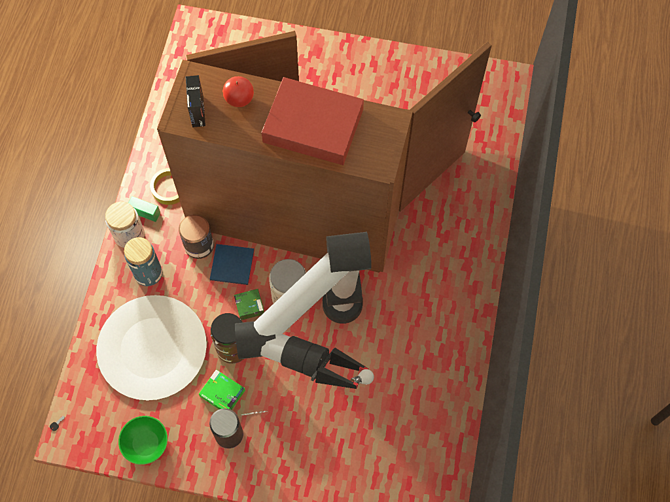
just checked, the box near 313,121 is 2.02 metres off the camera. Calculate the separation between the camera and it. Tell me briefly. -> You said it's 2.02 metres.
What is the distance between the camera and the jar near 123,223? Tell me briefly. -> That's 2.37 metres.
